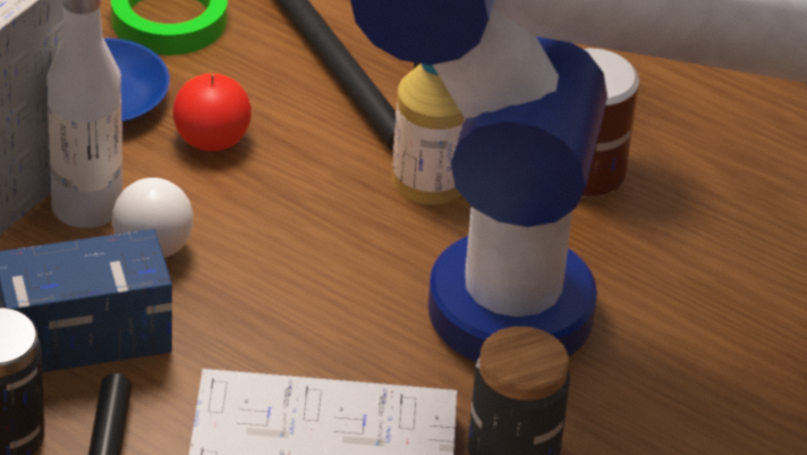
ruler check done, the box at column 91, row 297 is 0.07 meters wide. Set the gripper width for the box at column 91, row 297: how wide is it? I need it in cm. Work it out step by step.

Real span ~ 7.0 cm, as given
No estimate is needed, so the answer is 7.0 cm.
